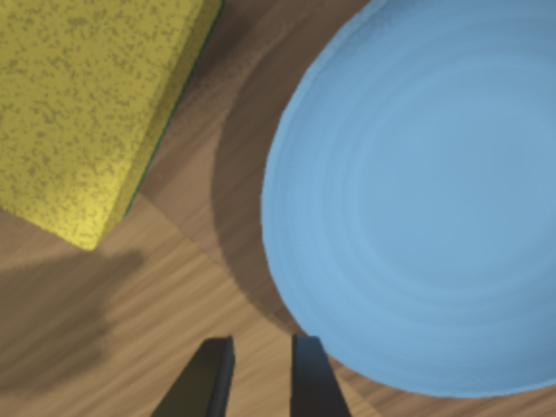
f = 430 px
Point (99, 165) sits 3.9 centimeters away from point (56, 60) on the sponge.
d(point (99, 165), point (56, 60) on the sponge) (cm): 3.9
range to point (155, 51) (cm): 16.7
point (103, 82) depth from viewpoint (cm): 17.2
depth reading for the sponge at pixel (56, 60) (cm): 17.1
